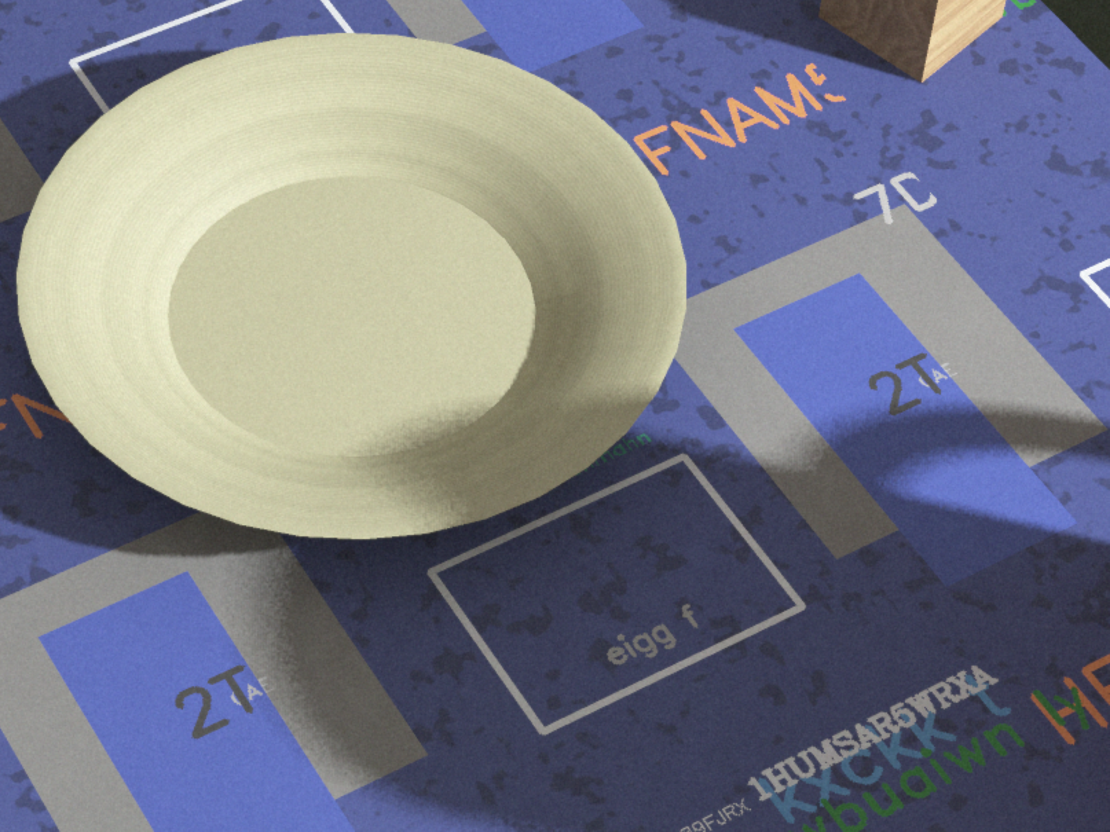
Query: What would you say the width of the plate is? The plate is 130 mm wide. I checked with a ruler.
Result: The stated value is 130 mm.
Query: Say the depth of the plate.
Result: 636 mm.
